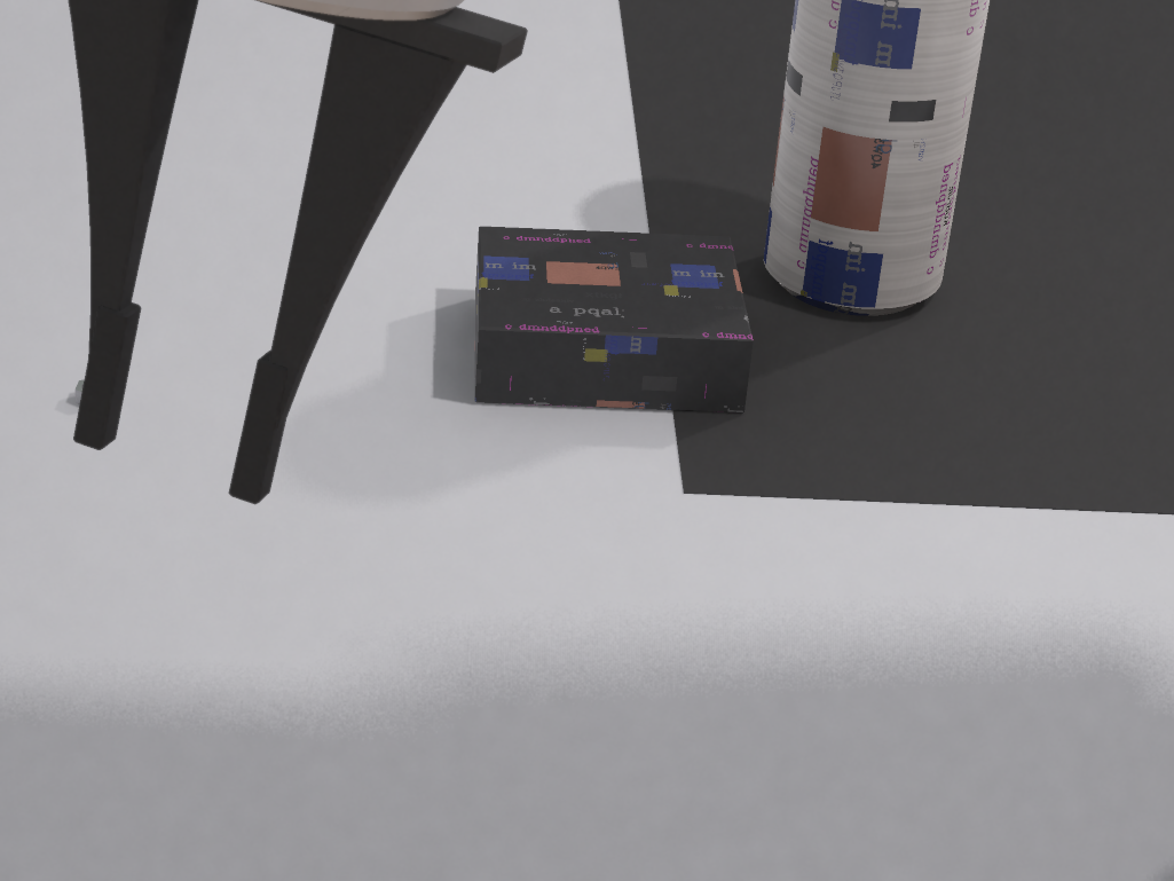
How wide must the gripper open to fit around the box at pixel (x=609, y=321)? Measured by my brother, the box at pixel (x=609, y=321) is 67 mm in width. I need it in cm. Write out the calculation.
Physical size ~ 6.7 cm, as given
No estimate is needed, so the answer is 6.7 cm.
